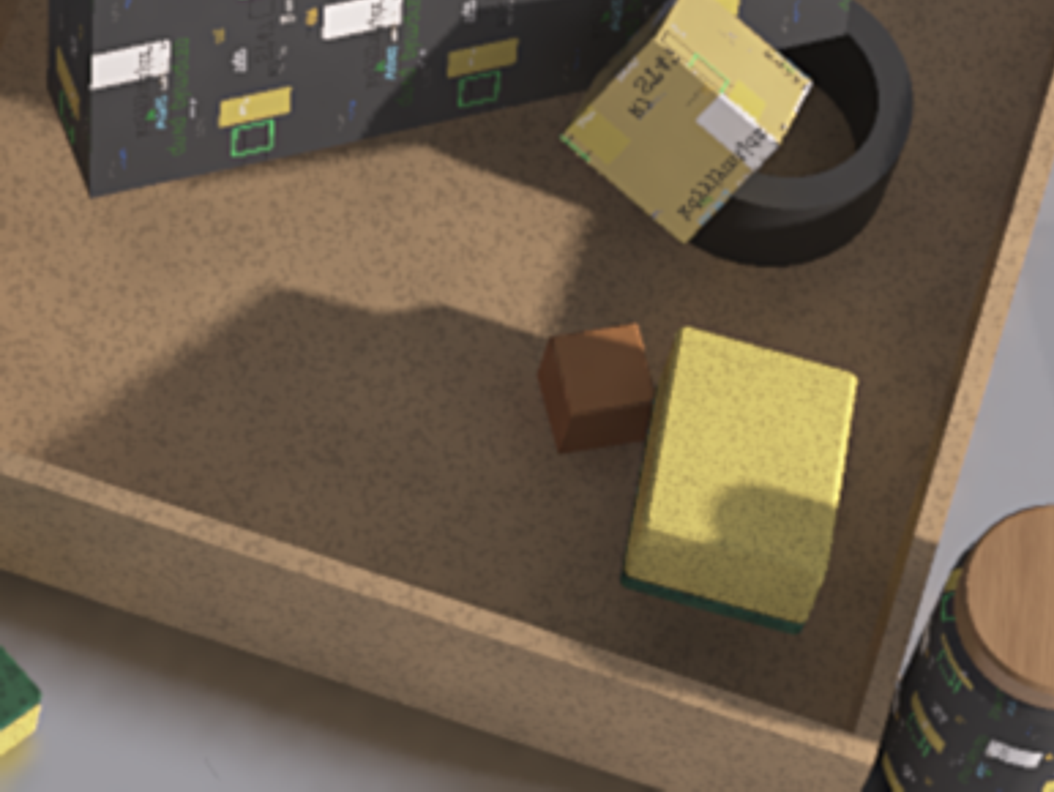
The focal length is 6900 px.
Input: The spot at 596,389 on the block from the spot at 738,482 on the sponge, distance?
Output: Around 0.1 m, point to point.
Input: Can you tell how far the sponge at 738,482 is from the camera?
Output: I'd say 2.5 m.
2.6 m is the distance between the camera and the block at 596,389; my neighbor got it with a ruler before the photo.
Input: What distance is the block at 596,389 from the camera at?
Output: Depth: 2.6 m.
